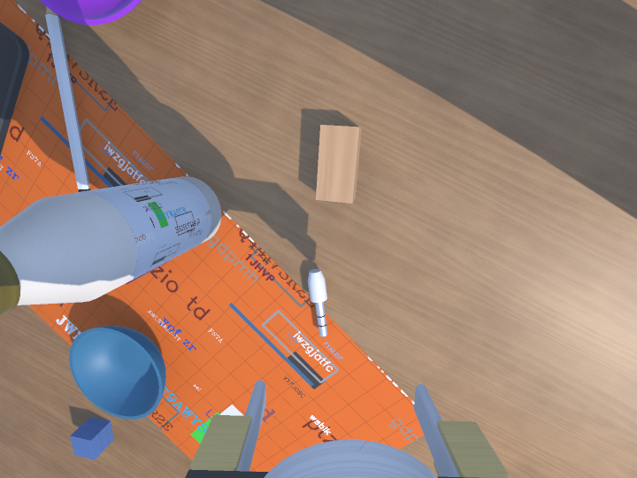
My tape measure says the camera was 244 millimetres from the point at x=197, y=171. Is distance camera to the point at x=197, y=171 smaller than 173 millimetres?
no
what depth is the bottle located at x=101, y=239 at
around 147 millimetres
